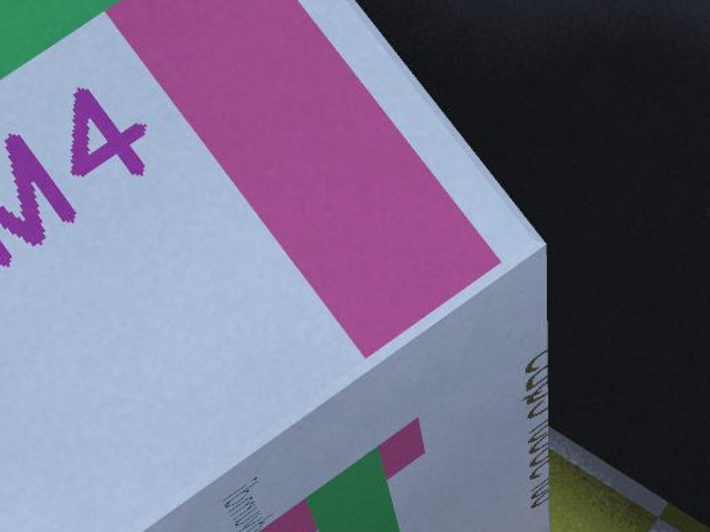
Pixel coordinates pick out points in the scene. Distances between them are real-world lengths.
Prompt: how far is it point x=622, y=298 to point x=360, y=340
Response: 21cm.

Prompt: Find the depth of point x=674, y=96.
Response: 45cm.

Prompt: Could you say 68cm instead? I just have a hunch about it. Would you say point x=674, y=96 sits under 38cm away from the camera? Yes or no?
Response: No.

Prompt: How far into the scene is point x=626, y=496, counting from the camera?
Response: 43cm.

